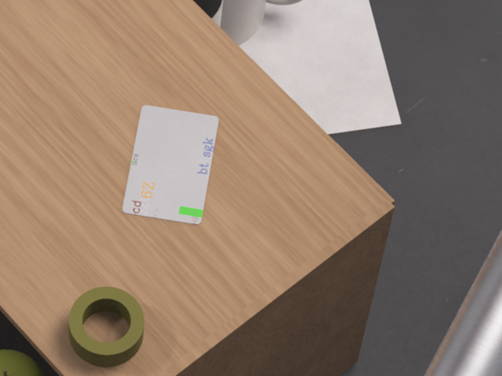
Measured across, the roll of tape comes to 0.05 m.
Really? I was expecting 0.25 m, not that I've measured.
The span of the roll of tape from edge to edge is 0.05 m.
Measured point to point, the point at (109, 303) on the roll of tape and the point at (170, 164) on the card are 0.12 m apart.
